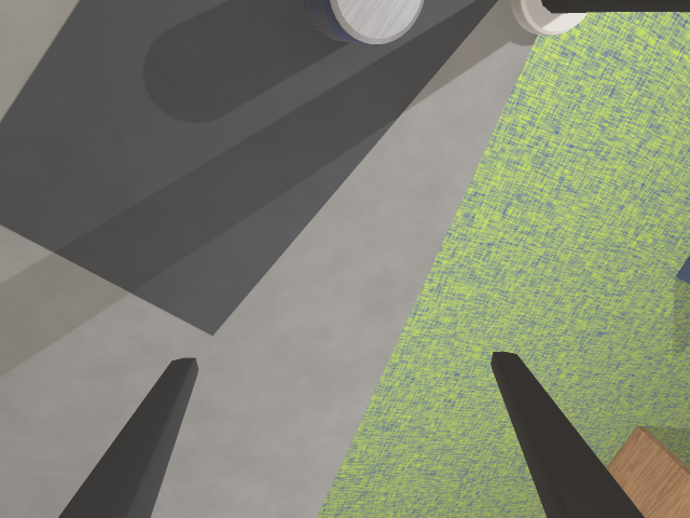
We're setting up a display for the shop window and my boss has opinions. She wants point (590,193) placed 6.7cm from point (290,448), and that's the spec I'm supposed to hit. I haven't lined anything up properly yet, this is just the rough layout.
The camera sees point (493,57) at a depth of 48.7cm.
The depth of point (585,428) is 205.7cm.
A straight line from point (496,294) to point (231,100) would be 133.2cm long.
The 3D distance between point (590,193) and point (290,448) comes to 129.9cm.
